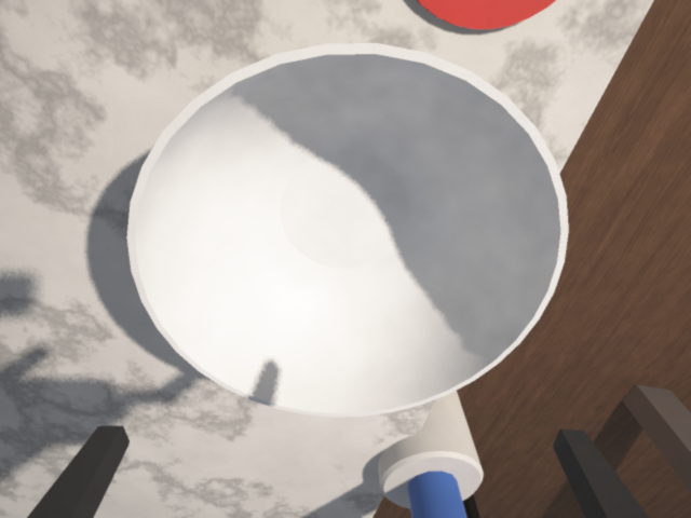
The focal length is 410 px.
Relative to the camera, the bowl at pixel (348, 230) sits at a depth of 235 mm.
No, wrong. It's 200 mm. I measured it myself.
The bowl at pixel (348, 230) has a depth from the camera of 200 mm.
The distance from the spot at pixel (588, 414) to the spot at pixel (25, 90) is 1557 mm.
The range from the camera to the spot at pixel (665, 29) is 719 mm.
